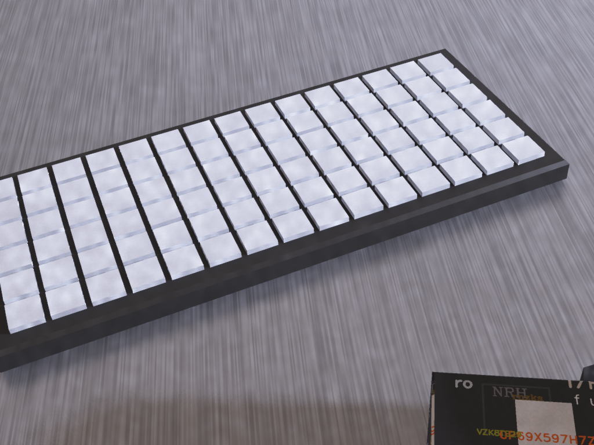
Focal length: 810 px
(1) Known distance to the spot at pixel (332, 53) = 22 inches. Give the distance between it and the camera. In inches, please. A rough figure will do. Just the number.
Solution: 22
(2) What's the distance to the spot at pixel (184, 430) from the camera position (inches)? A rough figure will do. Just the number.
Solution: 14
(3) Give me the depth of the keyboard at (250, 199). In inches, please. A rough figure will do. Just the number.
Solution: 17
